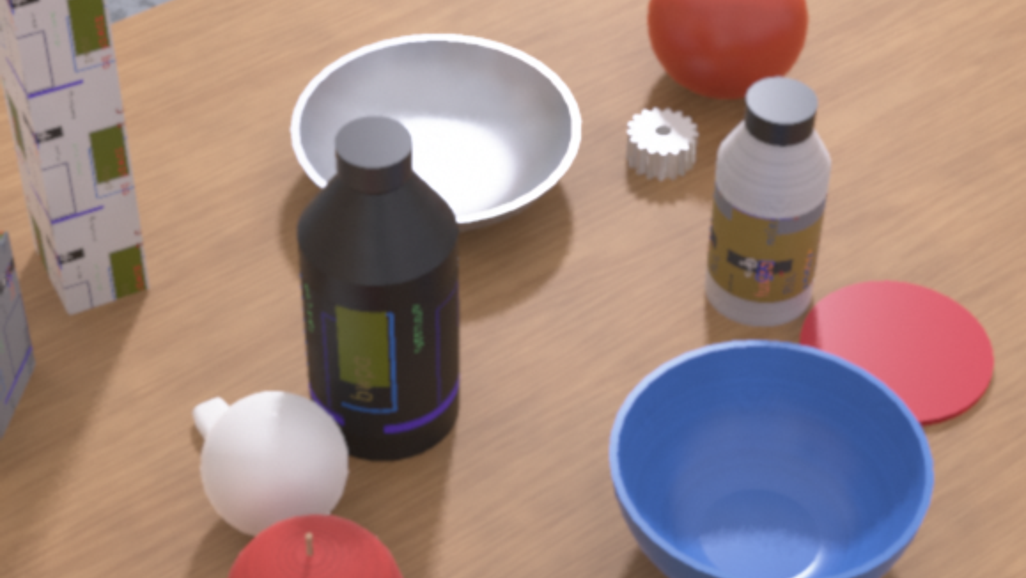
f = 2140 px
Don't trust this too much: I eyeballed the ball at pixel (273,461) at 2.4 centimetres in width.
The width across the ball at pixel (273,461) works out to 5.6 centimetres.
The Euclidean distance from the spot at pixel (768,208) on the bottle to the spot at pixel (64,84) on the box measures 29.7 centimetres.
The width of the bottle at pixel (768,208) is 4.8 centimetres.
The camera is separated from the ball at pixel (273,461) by 82.9 centimetres.
